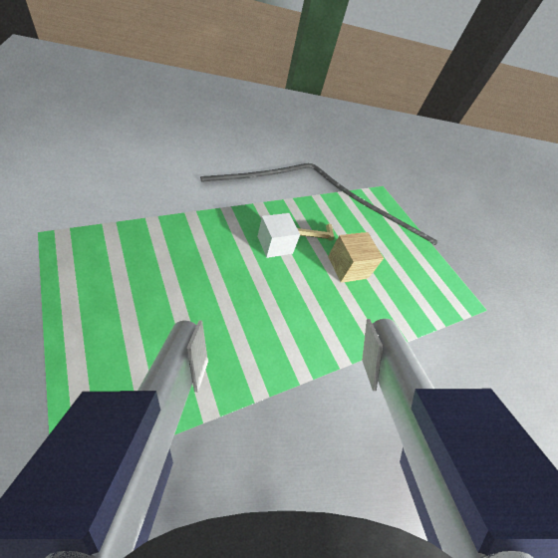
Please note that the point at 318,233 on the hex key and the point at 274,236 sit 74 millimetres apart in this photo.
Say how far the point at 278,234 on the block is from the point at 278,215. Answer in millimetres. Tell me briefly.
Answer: I get 28 millimetres.
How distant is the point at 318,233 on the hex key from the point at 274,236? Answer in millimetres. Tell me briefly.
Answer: 74 millimetres, going by the figure you gave.
